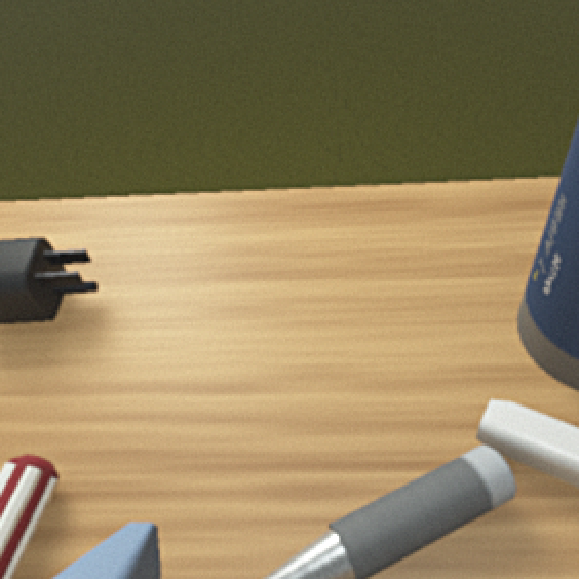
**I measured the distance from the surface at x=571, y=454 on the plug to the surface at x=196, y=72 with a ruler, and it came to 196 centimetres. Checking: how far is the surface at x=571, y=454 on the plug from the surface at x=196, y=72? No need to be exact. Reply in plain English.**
The direct distance between the surface at x=571, y=454 on the plug and the surface at x=196, y=72 works out to 196 centimetres.

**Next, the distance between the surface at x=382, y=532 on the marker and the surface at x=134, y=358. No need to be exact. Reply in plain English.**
The surface at x=382, y=532 on the marker and the surface at x=134, y=358 are 12 centimetres apart.

